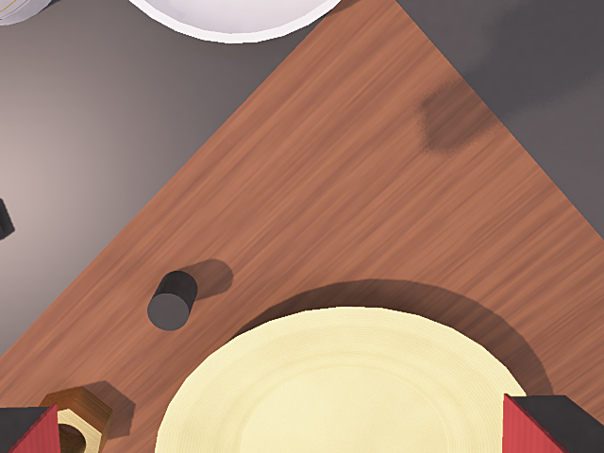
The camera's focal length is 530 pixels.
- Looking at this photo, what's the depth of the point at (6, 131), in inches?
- ~8.1 inches
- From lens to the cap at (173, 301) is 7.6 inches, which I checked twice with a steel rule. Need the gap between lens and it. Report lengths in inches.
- 7.6 inches
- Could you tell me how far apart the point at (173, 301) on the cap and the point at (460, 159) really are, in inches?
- ~4.7 inches
